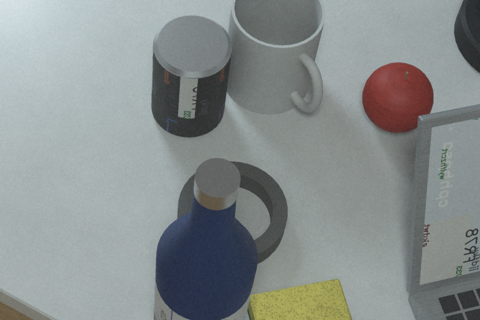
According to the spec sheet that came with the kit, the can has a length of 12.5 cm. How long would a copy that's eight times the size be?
100 cm
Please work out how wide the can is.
7.2 cm
